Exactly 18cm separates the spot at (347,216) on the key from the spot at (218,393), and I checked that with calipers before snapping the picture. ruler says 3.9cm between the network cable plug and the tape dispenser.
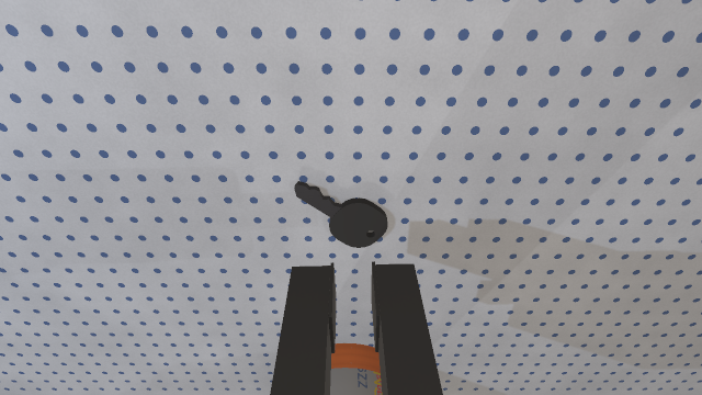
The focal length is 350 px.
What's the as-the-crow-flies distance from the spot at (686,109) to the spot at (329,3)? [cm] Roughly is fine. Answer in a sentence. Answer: Going straight from the spot at (686,109) to the spot at (329,3) covers 13cm.
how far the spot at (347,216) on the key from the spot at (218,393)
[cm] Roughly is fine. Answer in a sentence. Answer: The segment joining the spot at (347,216) on the key and the spot at (218,393) has a length of 18cm.
